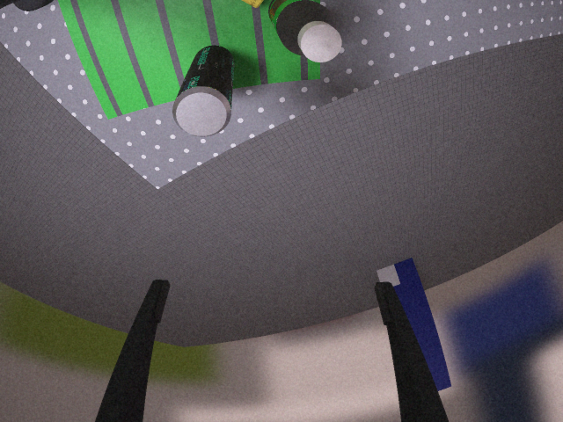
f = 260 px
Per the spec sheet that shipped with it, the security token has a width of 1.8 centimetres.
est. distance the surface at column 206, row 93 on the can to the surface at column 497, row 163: 209.9 centimetres
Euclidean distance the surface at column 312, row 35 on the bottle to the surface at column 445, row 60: 29.8 centimetres
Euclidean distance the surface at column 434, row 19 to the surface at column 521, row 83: 142.3 centimetres
